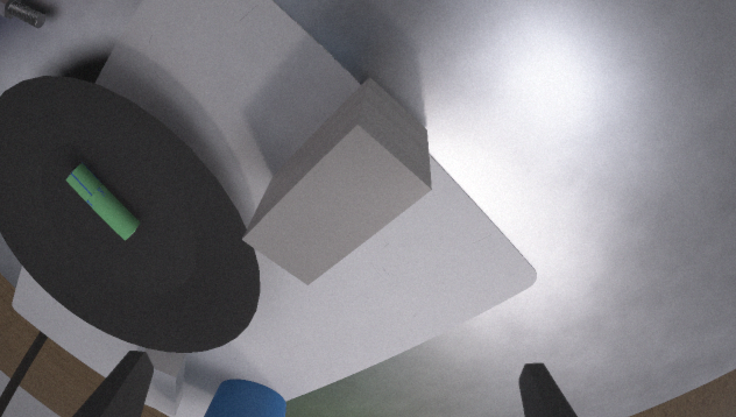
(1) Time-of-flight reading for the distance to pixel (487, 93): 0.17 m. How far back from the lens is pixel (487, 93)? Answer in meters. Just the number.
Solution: 0.17
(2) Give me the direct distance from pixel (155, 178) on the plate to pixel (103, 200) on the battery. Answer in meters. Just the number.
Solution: 0.035
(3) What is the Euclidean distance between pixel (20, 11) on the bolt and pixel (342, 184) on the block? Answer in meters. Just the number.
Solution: 0.186
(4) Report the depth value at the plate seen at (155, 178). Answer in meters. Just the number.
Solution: 0.204
